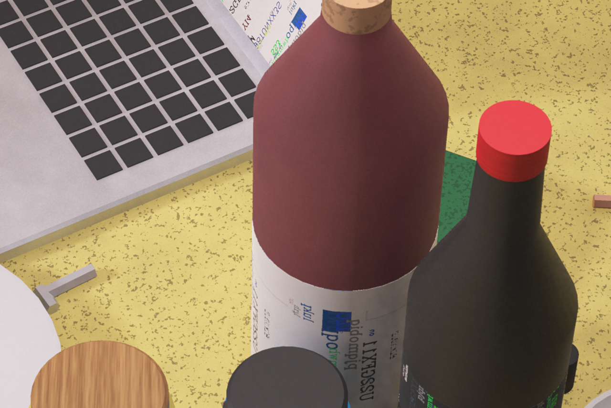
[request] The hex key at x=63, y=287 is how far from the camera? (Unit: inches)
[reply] 52.4
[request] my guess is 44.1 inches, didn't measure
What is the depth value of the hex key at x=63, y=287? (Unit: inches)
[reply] 52.4
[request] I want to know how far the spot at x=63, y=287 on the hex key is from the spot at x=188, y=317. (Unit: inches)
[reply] 2.7
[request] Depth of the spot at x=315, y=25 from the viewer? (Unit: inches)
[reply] 42.3
